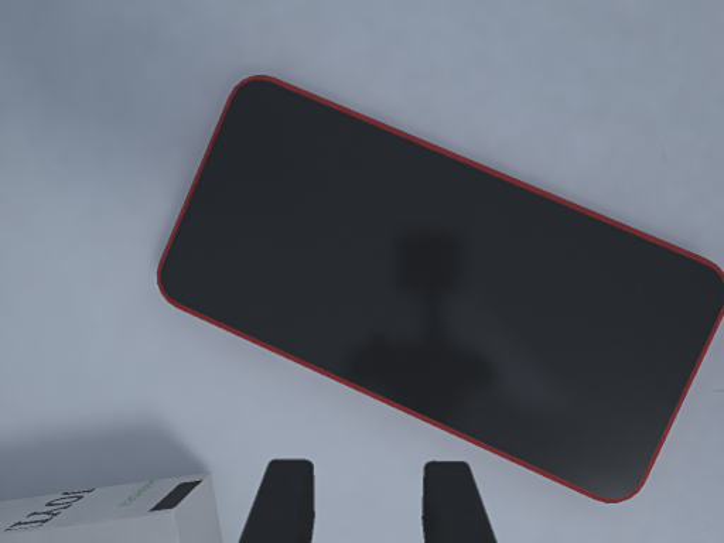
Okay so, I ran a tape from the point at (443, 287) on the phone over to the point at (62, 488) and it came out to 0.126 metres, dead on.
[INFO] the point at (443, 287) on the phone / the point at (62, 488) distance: 0.126 metres
